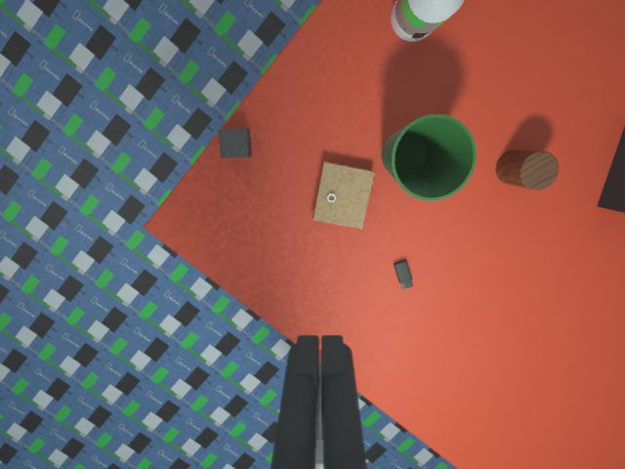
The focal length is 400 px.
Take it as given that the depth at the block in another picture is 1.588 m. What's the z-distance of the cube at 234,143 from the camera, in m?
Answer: Approximately 0.445 m
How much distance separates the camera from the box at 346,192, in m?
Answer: Approximately 0.47 m
